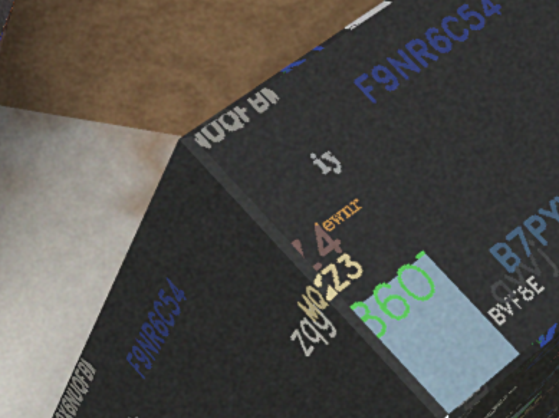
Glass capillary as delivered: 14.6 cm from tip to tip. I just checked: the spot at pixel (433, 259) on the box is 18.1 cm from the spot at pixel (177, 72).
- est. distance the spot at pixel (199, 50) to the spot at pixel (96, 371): 13.9 cm
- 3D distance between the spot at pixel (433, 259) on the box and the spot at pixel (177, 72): 18.1 cm
